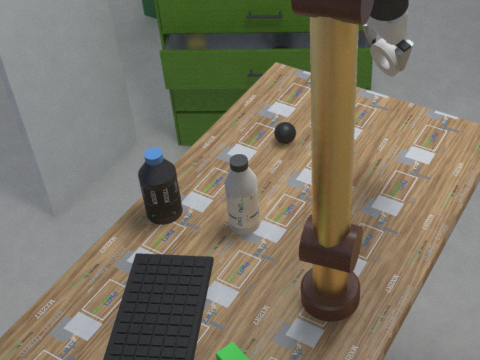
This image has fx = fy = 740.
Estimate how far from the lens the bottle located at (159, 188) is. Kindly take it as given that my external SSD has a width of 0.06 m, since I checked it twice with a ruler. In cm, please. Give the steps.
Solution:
Actual size ≈ 6.1 cm
Edge pixels: (141, 189), (177, 182)
Apparent size = sqrt((177 - 141)^2 + (189 - 182)^2) = 37 px
Depth = focal length * actual size / apparent size = 740 * 6.1 / 37 = 122.0 cm
